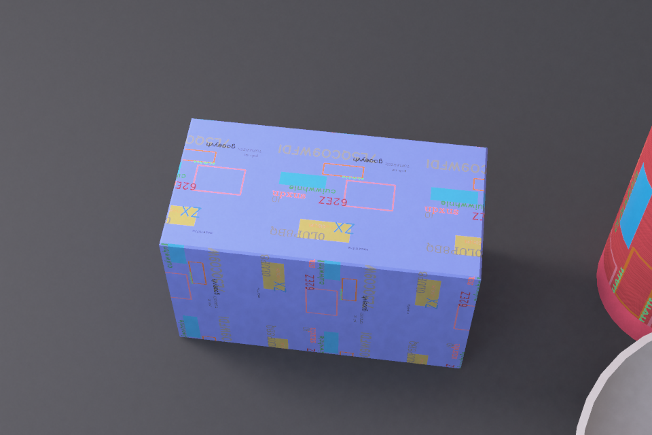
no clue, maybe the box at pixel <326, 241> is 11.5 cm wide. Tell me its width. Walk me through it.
Depth ≈ 40.5 cm
Opposite edges: (163, 227), (482, 258)
Size in the image = √((482 - 163)² + (258 - 227)²) = 321 px
Focal length ≈ 1080 px
True size = depth · size in the image / focal length = 40.5 · 321 / 1080 = 12.0 cm
